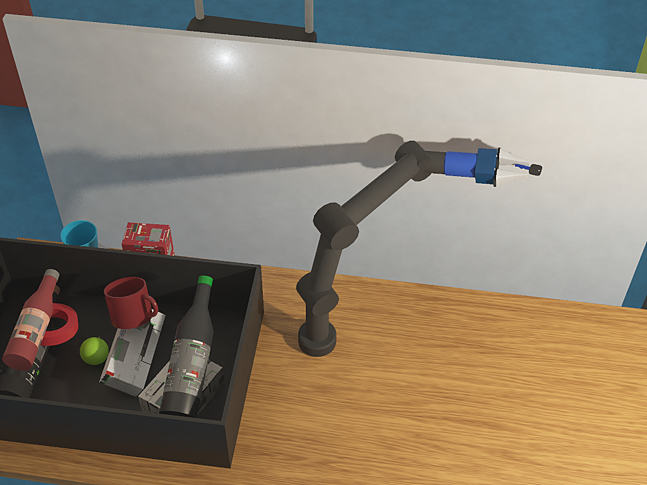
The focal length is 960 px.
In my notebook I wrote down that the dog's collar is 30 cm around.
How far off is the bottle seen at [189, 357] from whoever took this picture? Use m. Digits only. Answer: 1.93
